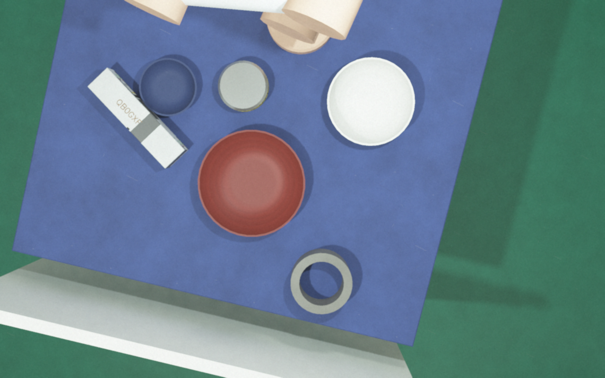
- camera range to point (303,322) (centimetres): 139
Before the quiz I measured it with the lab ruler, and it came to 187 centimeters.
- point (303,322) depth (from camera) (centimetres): 187
